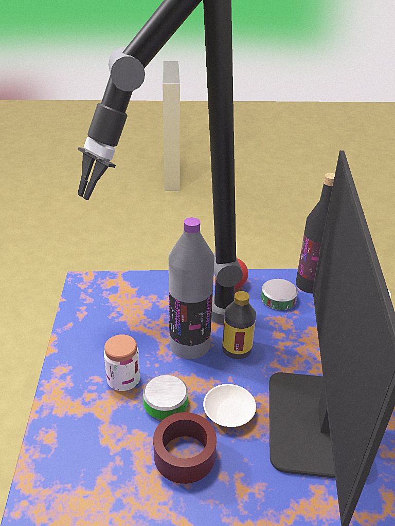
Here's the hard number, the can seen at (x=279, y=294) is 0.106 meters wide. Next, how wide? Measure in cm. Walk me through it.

Physical span = 10.6 cm (given)
No estimate is needed, so the answer is 10.6 cm.
